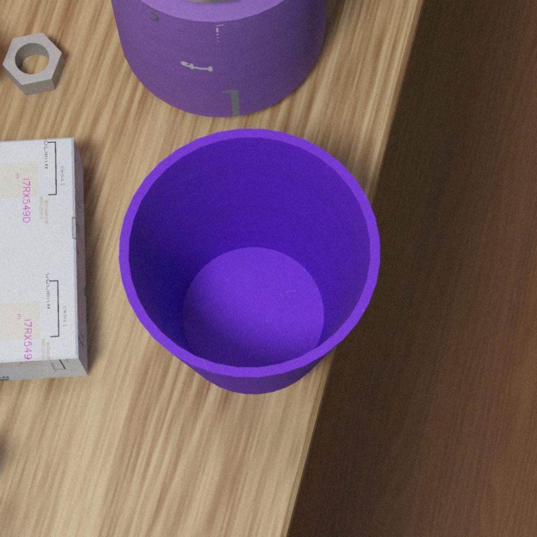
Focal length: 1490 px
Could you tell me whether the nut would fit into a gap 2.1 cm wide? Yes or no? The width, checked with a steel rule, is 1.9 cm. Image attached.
yes
